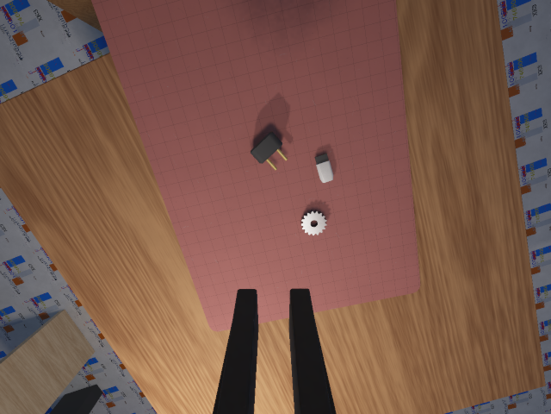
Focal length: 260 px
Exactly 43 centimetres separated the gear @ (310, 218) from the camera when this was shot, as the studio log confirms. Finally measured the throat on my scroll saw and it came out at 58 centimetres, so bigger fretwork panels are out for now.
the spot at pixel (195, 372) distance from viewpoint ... 53 centimetres.
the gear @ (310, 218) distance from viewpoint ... 43 centimetres.
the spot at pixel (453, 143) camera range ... 41 centimetres.
